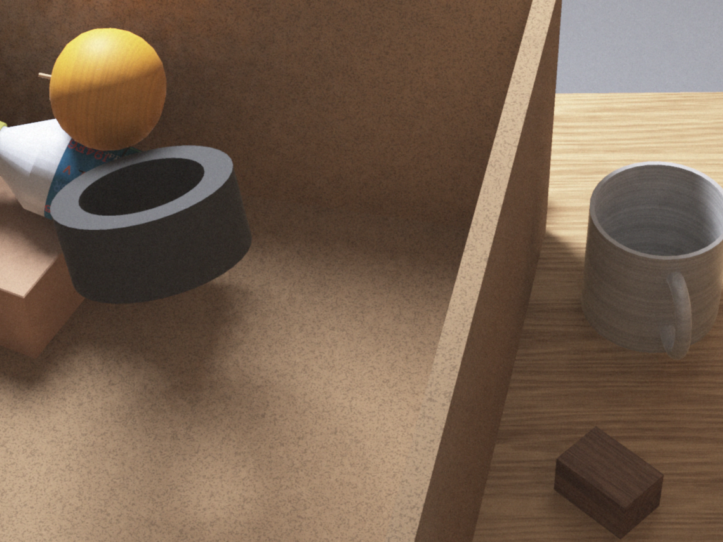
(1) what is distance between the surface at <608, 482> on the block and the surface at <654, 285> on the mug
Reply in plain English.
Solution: The 3D distance between the surface at <608, 482> on the block and the surface at <654, 285> on the mug comes to 0.138 m.
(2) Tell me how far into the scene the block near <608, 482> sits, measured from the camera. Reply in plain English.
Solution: The z-distance from the camera to the block near <608, 482> is 1.128 m.
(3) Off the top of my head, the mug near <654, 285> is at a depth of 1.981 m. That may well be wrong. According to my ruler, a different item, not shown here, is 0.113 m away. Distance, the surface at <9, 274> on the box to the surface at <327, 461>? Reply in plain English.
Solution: The straight-line distance between the surface at <9, 274> on the box and the surface at <327, 461> is 0.232 m.
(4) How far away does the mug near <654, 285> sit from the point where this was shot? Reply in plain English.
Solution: Measured from the camera, the mug near <654, 285> is 1.196 m away.
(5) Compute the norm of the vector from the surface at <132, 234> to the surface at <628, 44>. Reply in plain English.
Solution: Measured point to point, the surface at <132, 234> and the surface at <628, 44> are 1.799 m apart.
